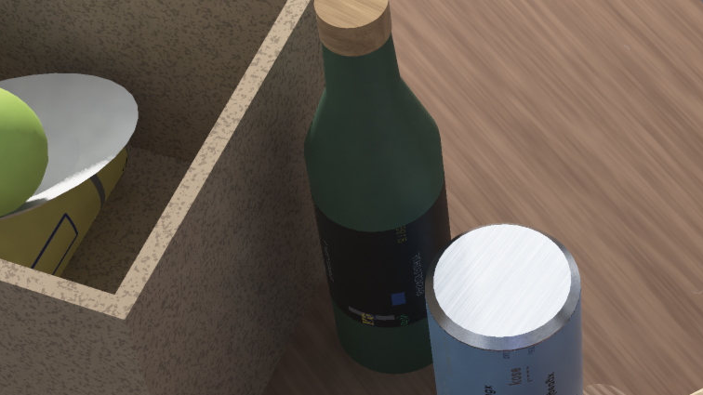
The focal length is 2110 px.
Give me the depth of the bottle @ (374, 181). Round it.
Approximately 90 cm.

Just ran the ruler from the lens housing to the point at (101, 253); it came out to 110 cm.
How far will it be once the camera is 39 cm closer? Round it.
Going by the figure you gave, it's 71 cm.

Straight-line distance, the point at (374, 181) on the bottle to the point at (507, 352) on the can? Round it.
I get 10 cm.

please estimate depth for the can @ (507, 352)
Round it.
That's 90 cm.

